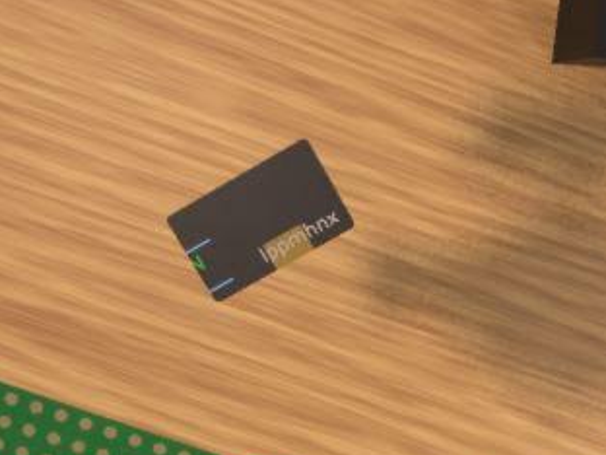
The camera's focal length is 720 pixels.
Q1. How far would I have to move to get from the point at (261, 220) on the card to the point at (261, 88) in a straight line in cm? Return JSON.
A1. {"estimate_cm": 6.9}

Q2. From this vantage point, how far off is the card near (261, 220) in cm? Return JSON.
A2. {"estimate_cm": 38}

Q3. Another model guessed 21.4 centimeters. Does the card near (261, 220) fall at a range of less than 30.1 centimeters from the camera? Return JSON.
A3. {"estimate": false}

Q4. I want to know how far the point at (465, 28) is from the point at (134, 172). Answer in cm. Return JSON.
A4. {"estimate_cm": 18.5}

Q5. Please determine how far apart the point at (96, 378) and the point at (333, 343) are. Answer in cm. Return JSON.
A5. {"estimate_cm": 13.3}

